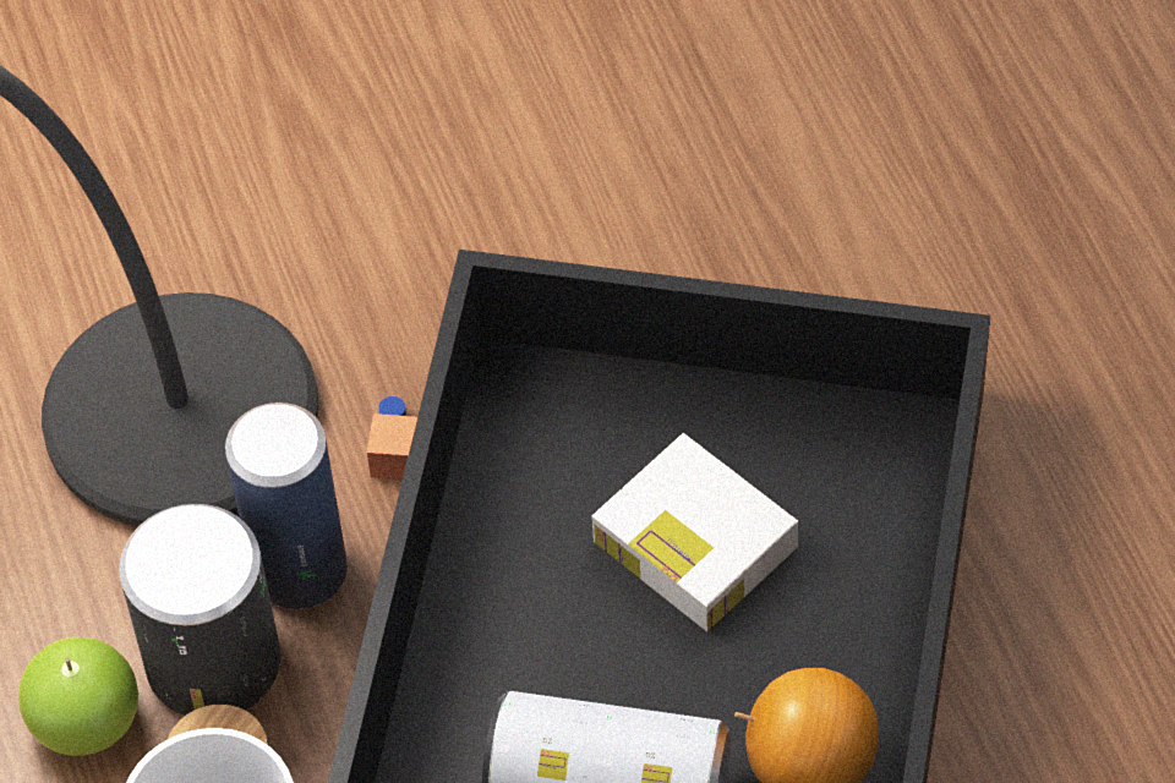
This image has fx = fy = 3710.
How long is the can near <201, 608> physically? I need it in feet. About 0.4 feet.
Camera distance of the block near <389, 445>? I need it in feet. 6.8 feet.
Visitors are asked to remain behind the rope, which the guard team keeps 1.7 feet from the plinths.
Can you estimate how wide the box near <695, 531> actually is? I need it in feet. I'd put it at 0.3 feet.
